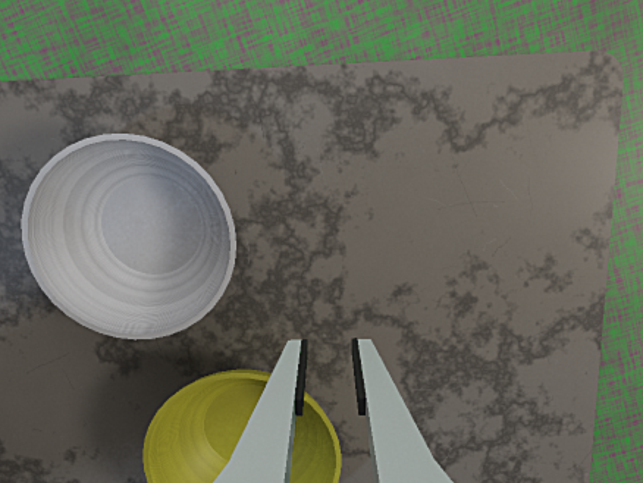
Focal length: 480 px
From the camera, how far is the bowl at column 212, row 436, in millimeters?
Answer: roughly 316 mm
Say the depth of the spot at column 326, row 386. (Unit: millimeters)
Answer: roughly 312 mm
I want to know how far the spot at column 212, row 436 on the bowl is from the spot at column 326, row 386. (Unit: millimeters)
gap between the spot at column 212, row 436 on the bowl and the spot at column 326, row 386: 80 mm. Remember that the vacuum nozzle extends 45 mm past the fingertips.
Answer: 80 mm
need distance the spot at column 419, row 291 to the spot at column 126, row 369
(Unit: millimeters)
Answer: roughly 187 mm
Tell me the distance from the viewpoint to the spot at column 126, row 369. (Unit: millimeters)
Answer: roughly 303 mm
